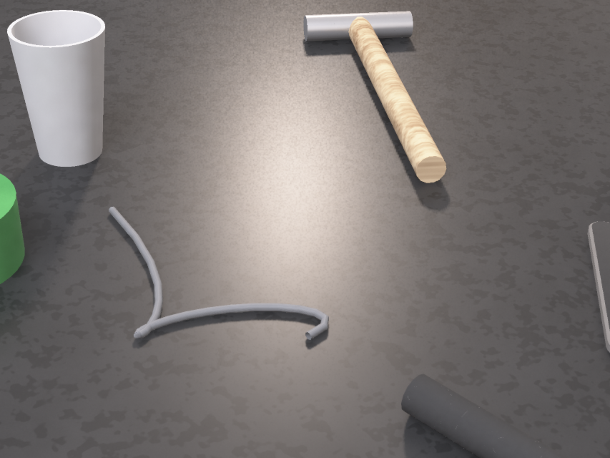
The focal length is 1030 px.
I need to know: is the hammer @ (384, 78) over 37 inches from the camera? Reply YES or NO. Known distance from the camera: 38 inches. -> YES
